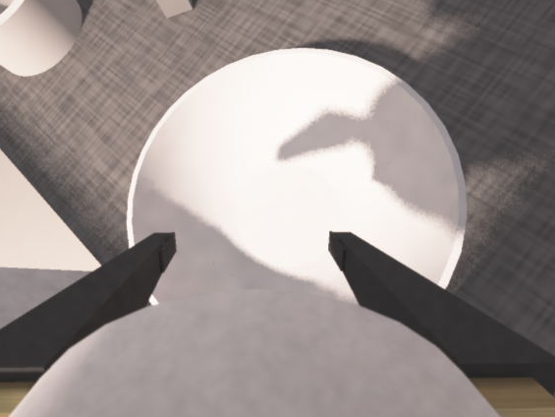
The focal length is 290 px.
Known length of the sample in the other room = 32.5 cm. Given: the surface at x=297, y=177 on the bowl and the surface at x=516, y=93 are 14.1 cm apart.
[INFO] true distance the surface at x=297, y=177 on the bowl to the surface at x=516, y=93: 14.1 cm
